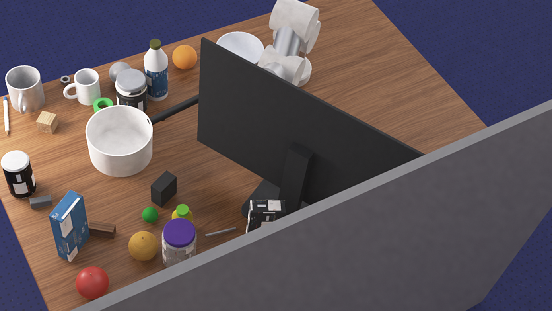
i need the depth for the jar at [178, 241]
Along the camera's viewing axis, the jar at [178, 241] is 1.68 meters out.

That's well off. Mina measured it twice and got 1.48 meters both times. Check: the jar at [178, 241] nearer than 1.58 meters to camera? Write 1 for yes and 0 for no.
1

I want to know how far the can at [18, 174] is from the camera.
The can at [18, 174] is at a depth of 1.56 meters.

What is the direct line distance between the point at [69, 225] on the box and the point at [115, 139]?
Going straight from the point at [69, 225] on the box to the point at [115, 139] covers 0.34 meters.

